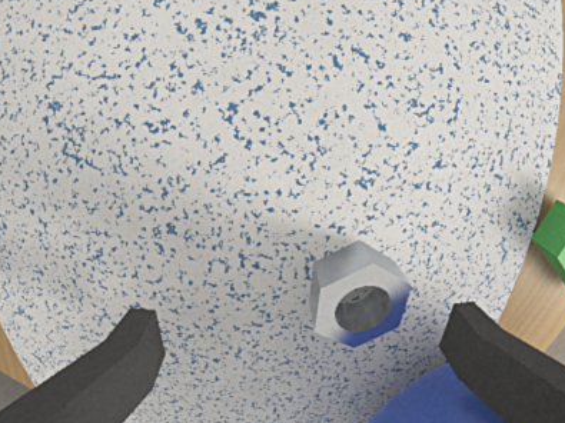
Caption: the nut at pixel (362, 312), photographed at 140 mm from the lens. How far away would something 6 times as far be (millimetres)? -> 840
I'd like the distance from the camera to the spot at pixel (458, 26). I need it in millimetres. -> 104
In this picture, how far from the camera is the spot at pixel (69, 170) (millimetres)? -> 116
